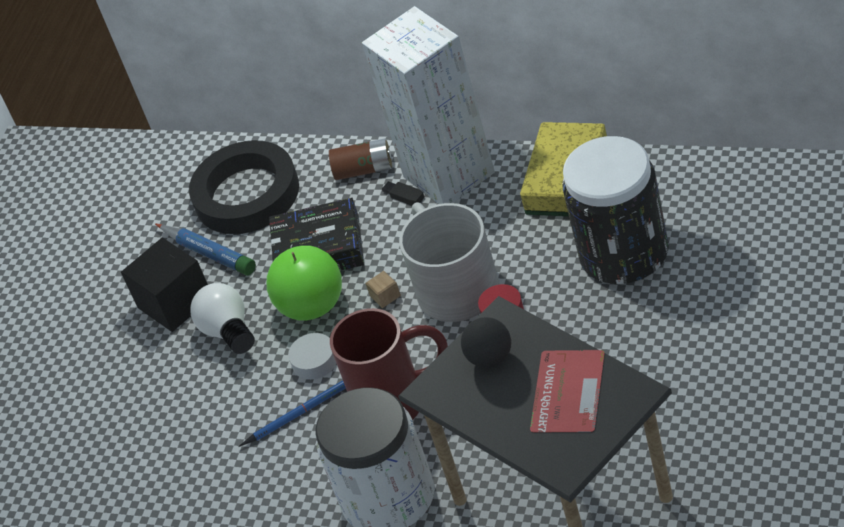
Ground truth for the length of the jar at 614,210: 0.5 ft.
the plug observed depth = 7.5 ft.
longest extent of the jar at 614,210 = 0.5 ft.
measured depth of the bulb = 7.1 ft.
